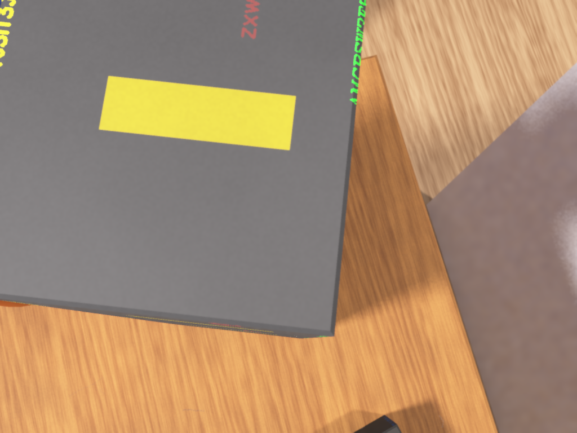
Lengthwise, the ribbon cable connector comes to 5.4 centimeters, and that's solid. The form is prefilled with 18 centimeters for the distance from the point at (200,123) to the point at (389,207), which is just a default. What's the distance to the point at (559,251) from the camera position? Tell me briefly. Roughly 59.9 centimeters.
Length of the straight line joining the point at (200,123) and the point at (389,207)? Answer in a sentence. They're about 23 centimeters apart.
